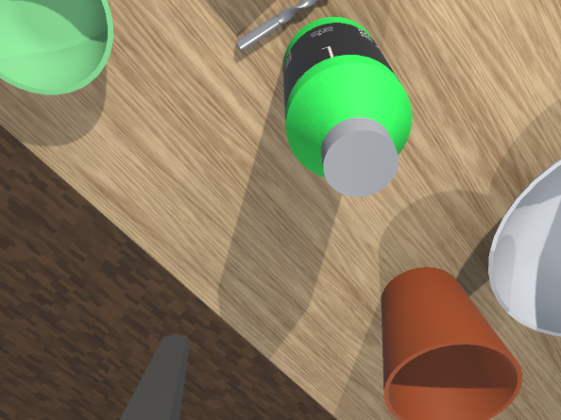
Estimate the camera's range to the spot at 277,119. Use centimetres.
around 33.6 centimetres
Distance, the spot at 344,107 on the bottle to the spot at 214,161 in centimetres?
around 15.2 centimetres
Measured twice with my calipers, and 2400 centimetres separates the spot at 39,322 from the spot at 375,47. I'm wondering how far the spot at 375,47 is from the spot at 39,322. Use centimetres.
2400 centimetres can't be right. It looks like about 132.6 centimetres.
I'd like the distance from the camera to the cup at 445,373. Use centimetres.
around 39.7 centimetres
